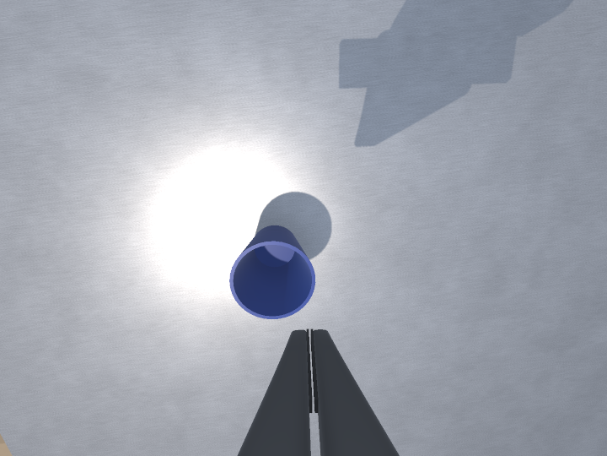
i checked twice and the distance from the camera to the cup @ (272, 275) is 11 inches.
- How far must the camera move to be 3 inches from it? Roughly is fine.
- Going by the figure you gave, it's 8 inches.
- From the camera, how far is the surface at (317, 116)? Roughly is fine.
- It's 10 inches away.
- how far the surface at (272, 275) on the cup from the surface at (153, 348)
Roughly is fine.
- Straight line: 6 inches.
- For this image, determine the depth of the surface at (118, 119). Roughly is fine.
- Depth: 10 inches.
